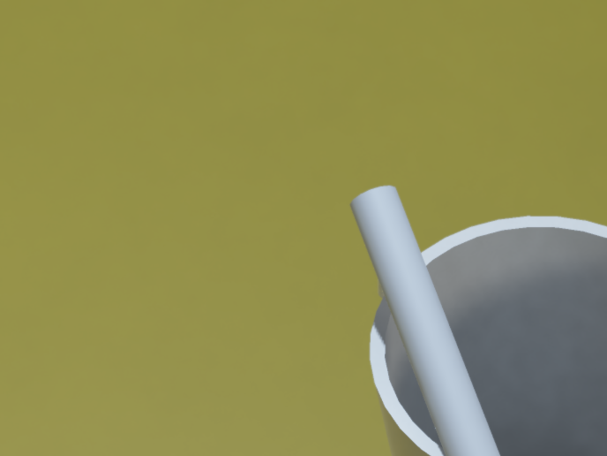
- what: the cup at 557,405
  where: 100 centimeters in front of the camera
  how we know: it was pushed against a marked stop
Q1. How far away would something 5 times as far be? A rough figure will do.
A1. 500 centimeters

